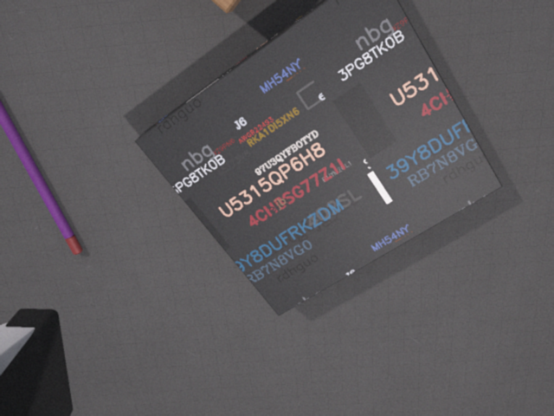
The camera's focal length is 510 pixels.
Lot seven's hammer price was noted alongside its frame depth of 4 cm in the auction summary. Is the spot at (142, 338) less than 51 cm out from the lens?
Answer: yes
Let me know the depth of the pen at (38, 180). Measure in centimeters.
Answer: 36 cm
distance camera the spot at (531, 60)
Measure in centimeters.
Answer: 33.1 cm
